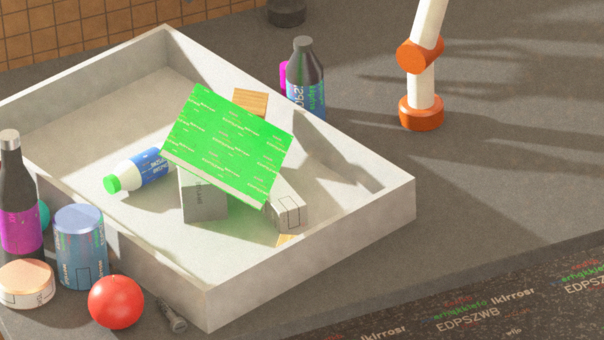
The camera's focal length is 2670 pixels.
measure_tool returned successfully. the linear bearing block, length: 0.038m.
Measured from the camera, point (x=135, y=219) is 4m away.
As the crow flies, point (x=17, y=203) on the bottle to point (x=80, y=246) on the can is 0.1m.
